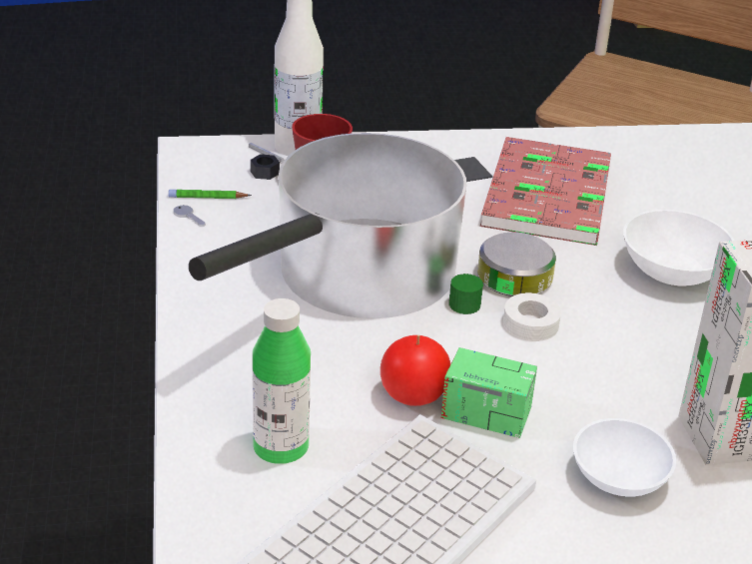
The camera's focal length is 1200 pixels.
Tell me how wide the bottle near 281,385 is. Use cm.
Roughly 4.8 centimetres
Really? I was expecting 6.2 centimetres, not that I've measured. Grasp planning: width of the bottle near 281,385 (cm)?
Roughly 4.8 centimetres
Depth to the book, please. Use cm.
Roughly 147.9 centimetres
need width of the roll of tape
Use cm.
Roughly 5.9 centimetres
